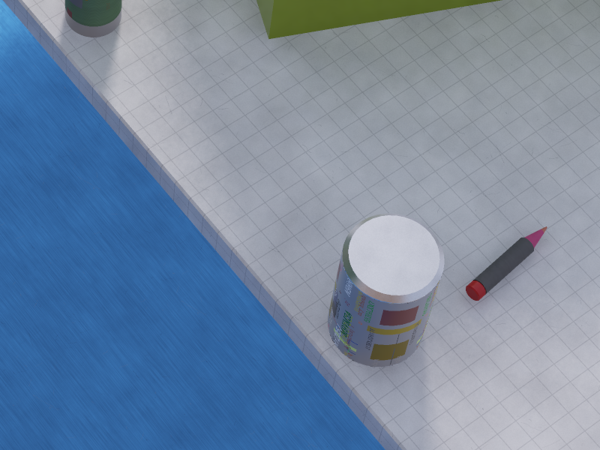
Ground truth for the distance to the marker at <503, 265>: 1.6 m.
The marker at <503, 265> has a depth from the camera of 1.6 m.
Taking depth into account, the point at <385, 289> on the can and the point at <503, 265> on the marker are 0.16 m apart.
